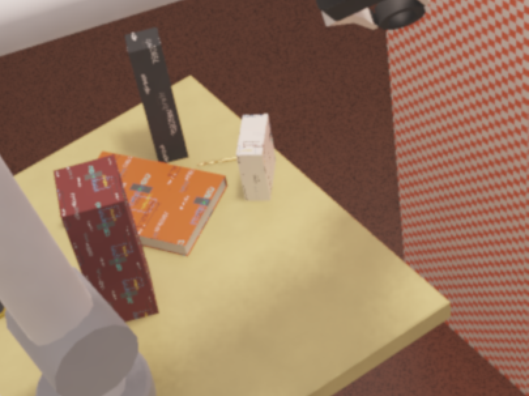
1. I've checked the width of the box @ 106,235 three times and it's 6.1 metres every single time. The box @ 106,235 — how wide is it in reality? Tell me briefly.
I think there's been a mix-up: it looks like 0.07 metres, not 6.1 metres.
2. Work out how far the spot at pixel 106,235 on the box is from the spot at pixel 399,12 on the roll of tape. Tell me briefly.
Roughly 0.38 metres in a straight line.
